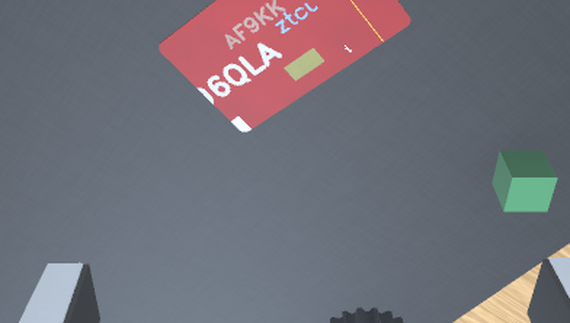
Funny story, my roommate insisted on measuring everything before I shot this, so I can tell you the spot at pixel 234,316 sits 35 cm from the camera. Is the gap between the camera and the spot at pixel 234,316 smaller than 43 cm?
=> yes
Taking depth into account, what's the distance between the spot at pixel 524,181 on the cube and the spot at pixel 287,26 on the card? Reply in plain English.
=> 12 cm
